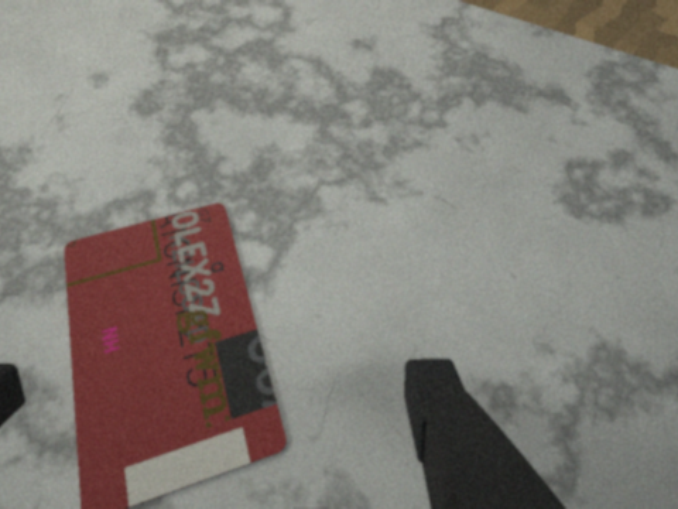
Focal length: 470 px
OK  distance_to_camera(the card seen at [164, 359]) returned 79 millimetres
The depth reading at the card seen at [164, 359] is 79 millimetres.
